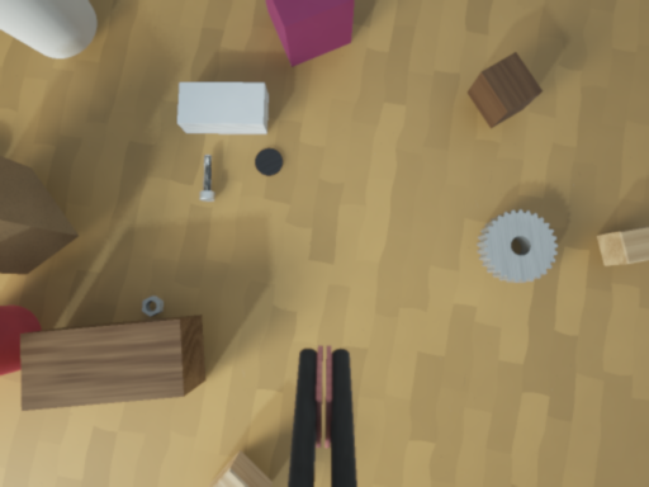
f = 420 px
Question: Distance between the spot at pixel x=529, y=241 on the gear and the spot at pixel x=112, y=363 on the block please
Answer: roughly 0.294m

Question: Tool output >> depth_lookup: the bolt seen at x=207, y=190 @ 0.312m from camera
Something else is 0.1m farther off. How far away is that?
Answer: That comes to 0.412m.

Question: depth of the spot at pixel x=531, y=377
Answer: That's 0.304m.

